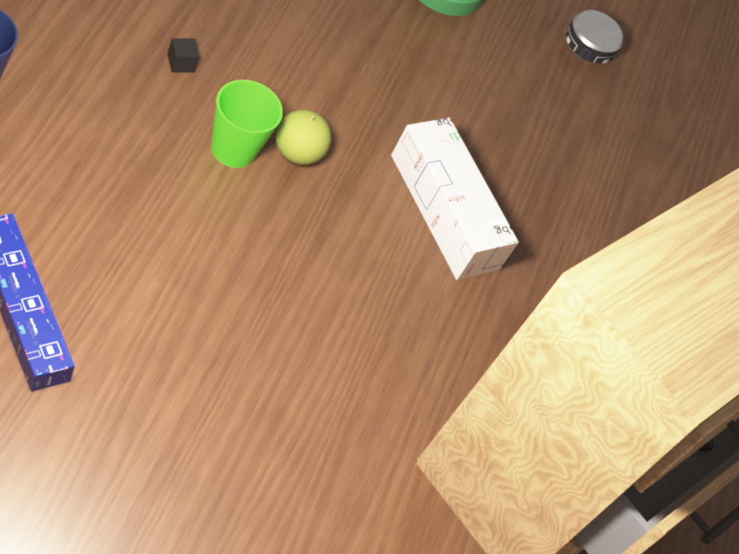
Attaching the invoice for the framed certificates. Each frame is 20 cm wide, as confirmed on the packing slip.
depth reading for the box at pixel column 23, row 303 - 154 cm
